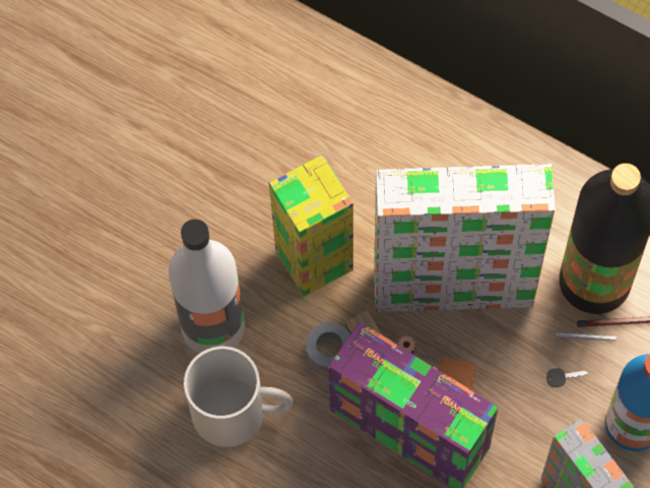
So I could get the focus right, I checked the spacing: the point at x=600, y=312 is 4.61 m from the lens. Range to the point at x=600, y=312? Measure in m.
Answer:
4.61 m
